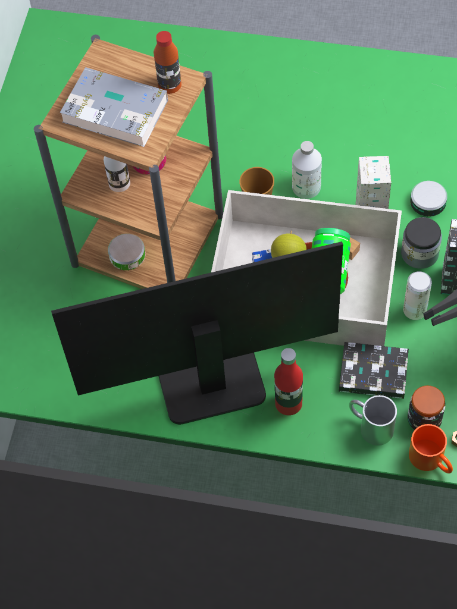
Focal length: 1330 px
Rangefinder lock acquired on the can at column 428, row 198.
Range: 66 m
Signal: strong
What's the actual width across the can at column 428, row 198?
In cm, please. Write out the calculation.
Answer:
66 m can't be right, so I'll go by the picture.
Depth ≈ 314.2 cm
Opposite edges: (410, 198), (446, 198)
Span in pixels = 446 - 410 = 36 px
Physical span = depth × span in pixels / focal length = 314.2 × 36 / 1330 = 8.5 cm
